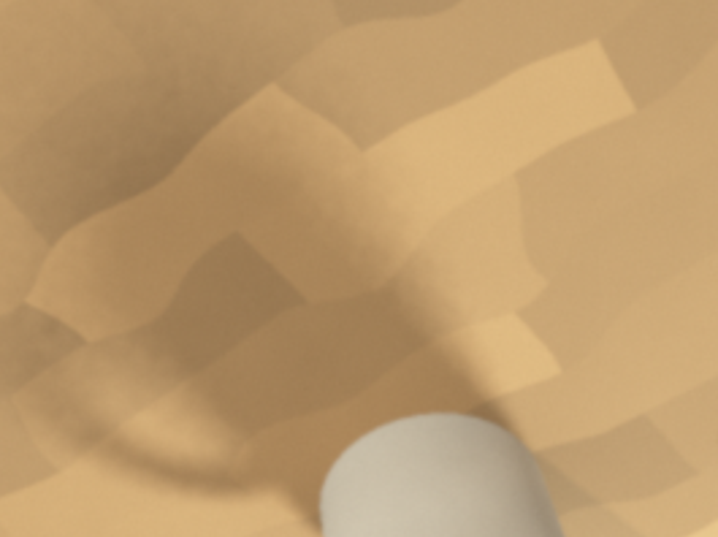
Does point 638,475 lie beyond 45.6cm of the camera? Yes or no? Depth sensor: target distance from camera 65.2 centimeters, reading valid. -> yes
